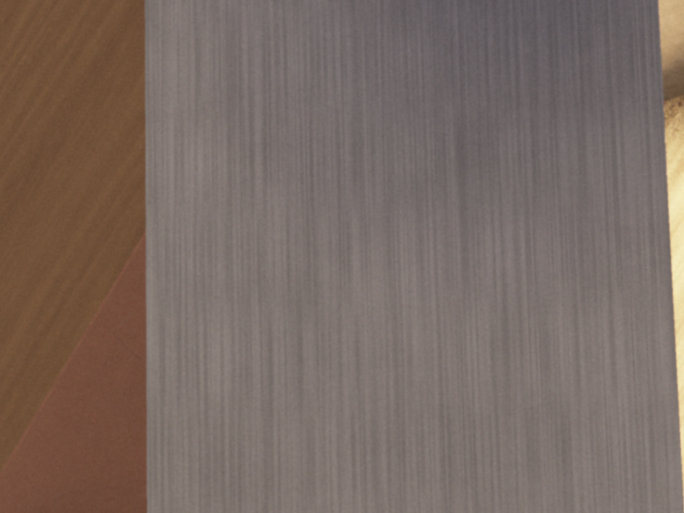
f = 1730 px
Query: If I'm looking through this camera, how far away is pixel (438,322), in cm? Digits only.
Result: 53.5
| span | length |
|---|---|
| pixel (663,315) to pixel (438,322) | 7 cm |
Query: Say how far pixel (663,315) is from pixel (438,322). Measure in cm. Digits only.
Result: 7
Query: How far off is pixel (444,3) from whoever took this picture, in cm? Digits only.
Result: 55
